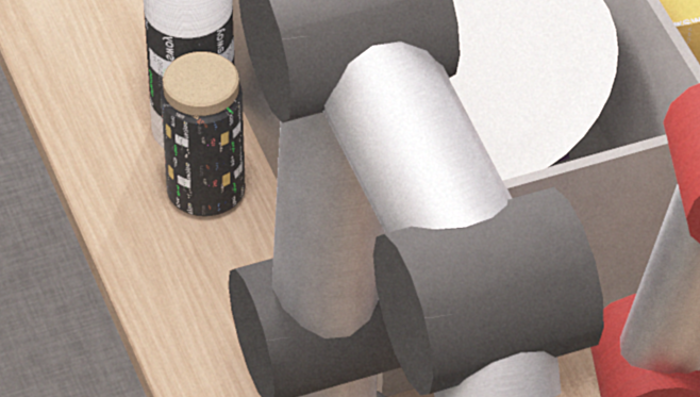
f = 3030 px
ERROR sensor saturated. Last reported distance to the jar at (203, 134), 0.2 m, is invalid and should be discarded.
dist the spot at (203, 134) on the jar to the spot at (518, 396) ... 0.7 m.
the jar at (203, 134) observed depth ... 2.5 m.
